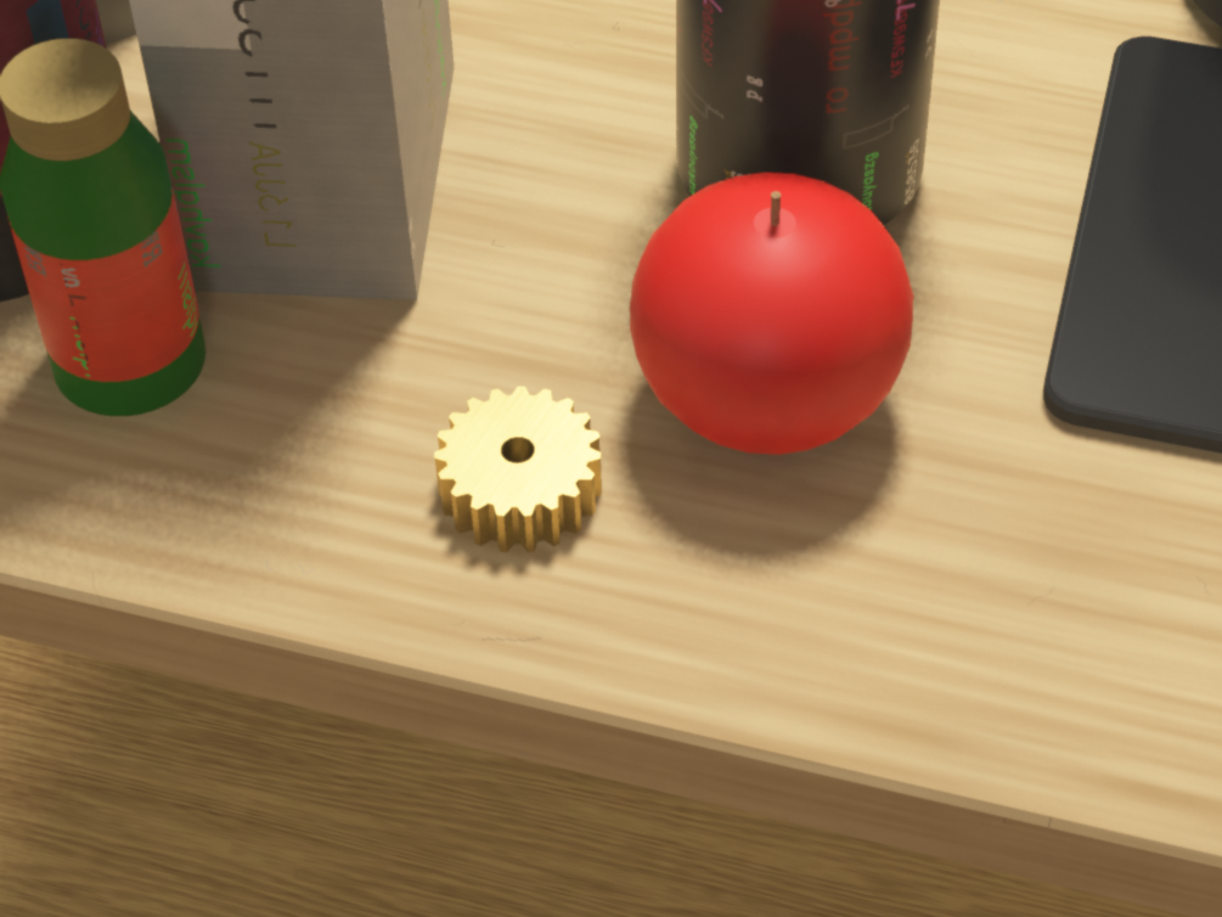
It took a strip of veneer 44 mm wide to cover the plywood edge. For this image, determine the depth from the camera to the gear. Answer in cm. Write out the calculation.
True size ≈ 4.3 cm
Opposite edges: (437, 475), (599, 464)
Size in the image = √((599 - 437)² + (475 - 464)²) = 162 px
Focal length ≈ 2650 px
Depth = focal length × true size / size in the image = 2650 × 4.3 / 162 = 70.3 cm
